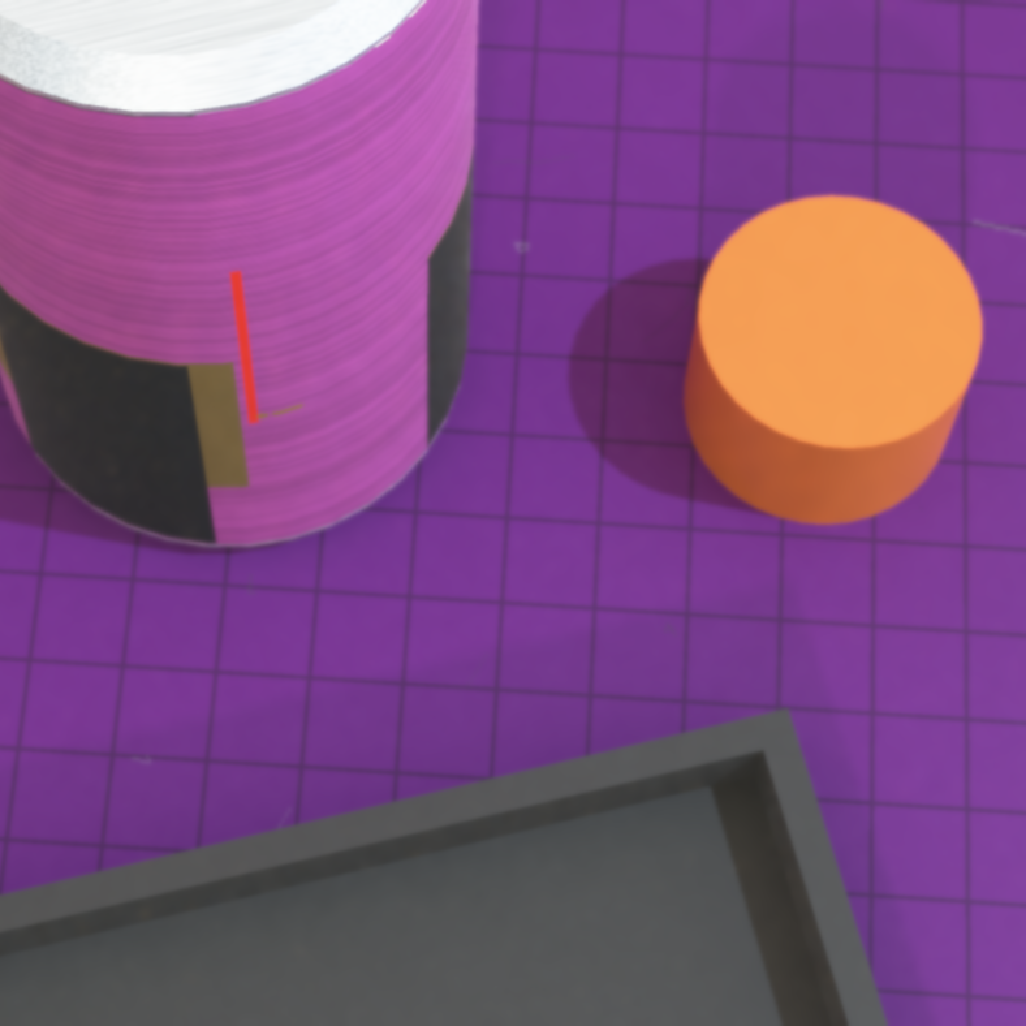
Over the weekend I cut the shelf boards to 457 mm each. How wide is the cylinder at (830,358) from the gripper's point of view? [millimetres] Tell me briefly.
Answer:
roughly 37 mm
